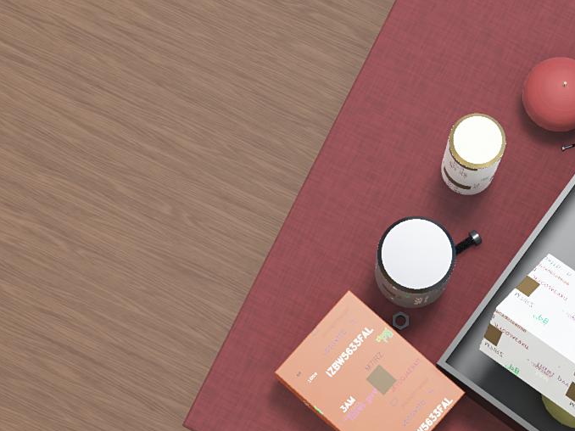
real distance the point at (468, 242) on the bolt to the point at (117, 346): 0.86 metres
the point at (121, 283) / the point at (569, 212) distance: 0.9 metres
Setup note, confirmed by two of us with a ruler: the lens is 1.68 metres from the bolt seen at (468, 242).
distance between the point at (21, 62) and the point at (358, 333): 0.99 metres
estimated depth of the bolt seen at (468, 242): 1.68 metres
